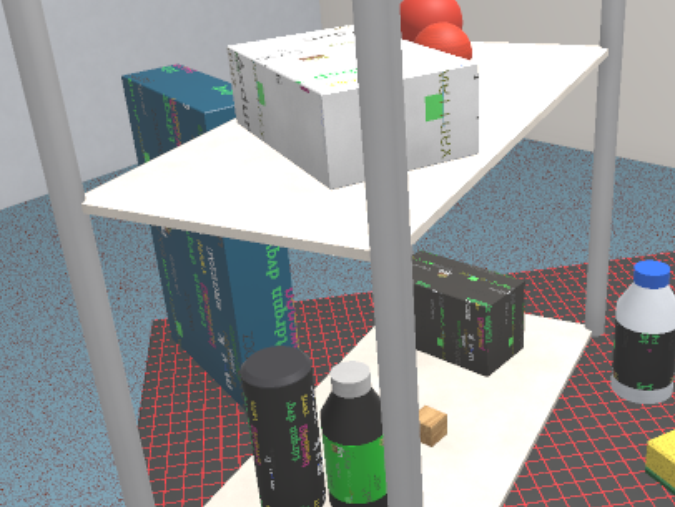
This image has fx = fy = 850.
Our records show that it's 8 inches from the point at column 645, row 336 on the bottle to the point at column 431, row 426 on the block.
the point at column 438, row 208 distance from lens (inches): 18
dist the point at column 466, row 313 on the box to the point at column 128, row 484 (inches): 14
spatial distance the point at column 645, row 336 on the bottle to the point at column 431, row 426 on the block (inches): 8
